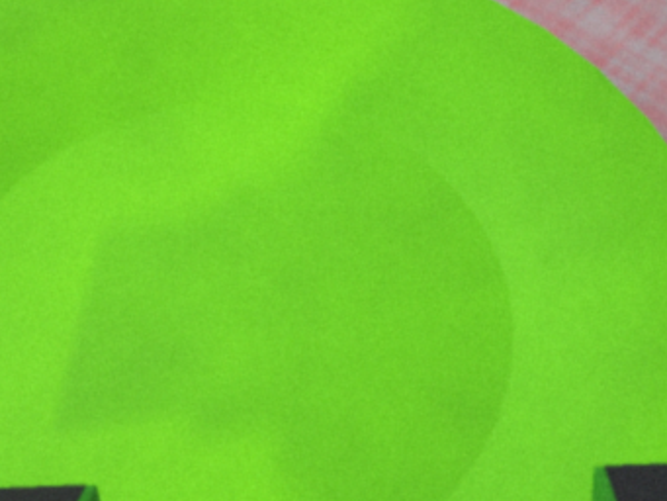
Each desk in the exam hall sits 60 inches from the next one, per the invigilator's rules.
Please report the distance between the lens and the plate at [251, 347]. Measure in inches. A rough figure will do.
Seen from the camera, the plate at [251, 347] lies at a depth of 7 inches.

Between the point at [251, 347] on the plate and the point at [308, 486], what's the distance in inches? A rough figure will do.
The segment joining the point at [251, 347] on the plate and the point at [308, 486] has a length of 1 inch.

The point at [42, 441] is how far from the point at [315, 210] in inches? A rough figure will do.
The Euclidean distance from the point at [315, 210] to the point at [42, 441] measures 3 inches.

